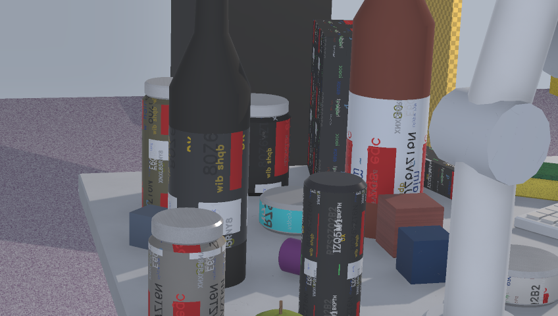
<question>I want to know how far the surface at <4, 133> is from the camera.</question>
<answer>Around 455.8 centimetres.</answer>
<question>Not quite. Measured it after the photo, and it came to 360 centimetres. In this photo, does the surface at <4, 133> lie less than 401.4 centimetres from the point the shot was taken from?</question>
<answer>Yes.</answer>
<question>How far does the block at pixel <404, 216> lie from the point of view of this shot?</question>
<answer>Around 86.4 centimetres.</answer>
